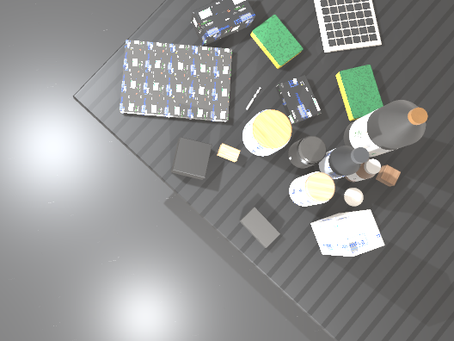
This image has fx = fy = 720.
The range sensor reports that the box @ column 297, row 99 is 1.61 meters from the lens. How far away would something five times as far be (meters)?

8.05 meters

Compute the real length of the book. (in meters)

0.24 meters

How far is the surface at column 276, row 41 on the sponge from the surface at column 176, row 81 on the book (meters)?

0.24 meters

